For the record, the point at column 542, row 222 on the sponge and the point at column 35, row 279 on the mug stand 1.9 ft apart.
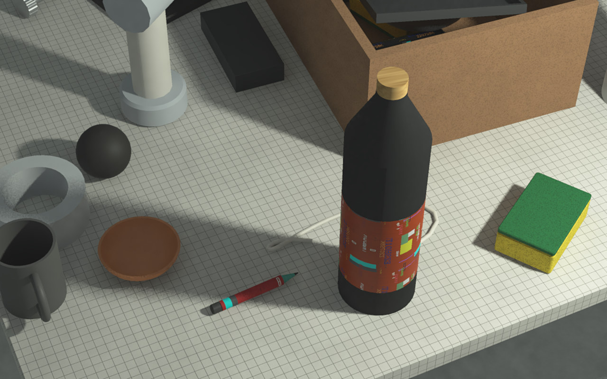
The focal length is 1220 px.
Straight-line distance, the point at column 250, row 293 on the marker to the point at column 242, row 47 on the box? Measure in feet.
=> 1.3 ft.
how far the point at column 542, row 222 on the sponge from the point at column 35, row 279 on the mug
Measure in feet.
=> 1.9 ft.
